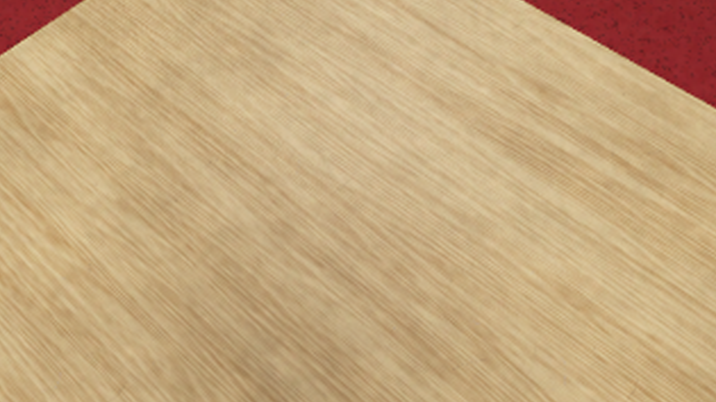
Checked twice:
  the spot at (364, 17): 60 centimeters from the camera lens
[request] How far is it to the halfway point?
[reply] 30 centimeters.
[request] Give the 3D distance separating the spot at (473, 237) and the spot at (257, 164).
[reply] 14.1 centimeters.
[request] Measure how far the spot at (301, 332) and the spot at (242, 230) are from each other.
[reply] 7.4 centimeters.
